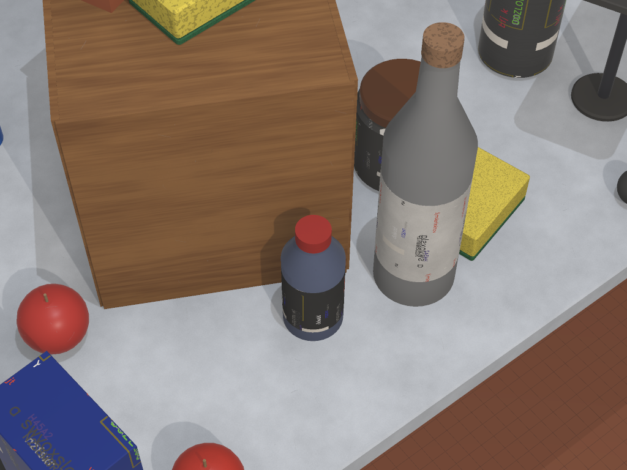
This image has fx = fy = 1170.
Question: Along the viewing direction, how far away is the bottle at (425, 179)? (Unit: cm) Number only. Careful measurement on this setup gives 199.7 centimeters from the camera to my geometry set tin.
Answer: 91.5

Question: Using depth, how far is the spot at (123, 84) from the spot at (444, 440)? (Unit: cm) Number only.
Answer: 92.5

